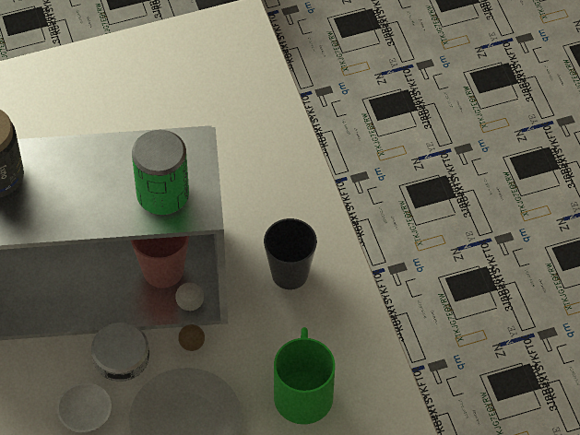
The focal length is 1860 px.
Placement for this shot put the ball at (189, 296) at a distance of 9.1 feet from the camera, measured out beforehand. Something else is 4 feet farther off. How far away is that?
13.1 feet
